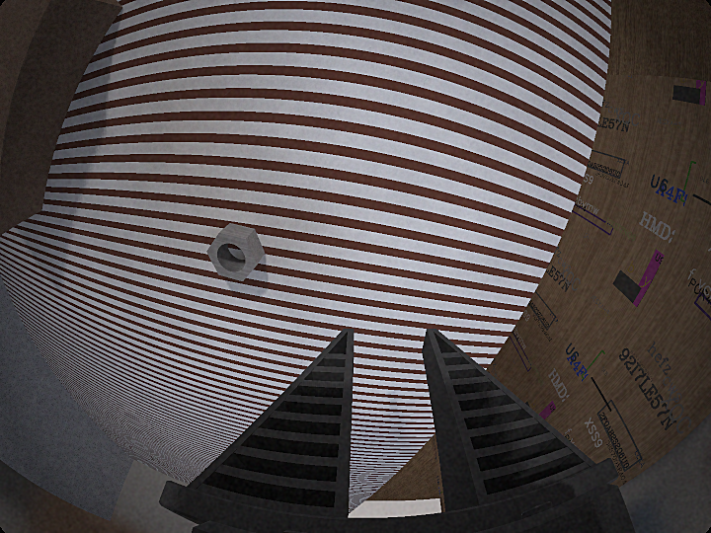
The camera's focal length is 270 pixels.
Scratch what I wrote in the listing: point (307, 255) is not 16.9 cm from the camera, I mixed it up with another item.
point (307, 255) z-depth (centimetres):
14.5
